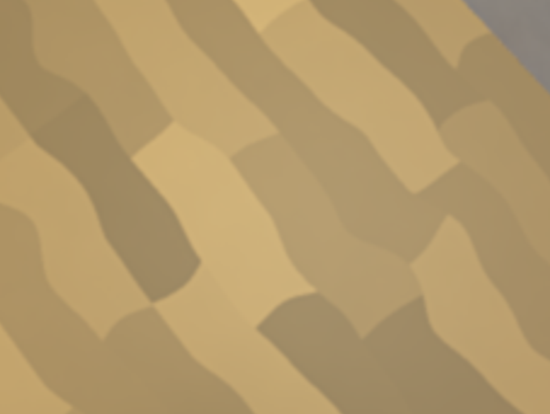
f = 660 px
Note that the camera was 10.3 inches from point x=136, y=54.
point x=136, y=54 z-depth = 10.3 inches
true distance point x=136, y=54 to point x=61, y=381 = 5 inches
